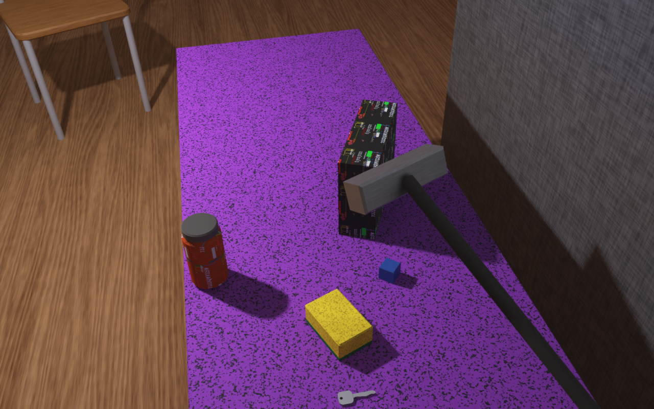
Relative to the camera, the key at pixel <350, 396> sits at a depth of 796 mm.
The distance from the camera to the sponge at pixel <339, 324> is 848 mm.
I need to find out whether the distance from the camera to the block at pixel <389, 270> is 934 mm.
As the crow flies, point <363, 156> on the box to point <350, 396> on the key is 375 mm.
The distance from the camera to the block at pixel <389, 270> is 944 mm.
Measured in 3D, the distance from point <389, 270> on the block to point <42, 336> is 1187 mm.
